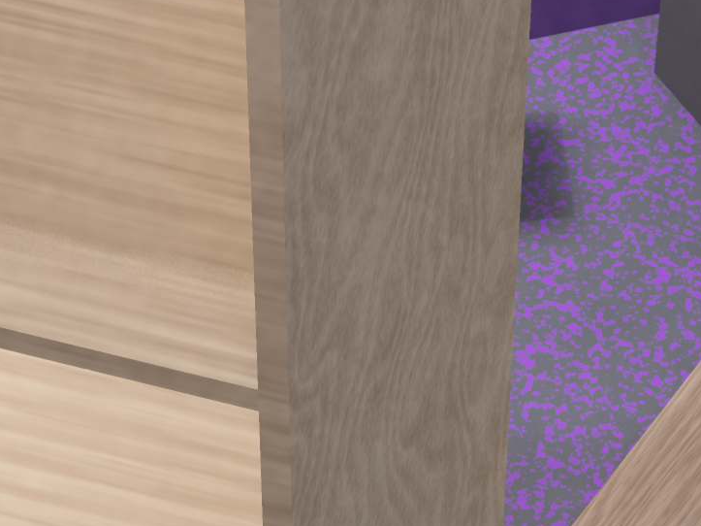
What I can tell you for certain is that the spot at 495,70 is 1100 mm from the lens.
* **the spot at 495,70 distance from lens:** 1100 mm
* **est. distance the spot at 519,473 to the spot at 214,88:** 654 mm
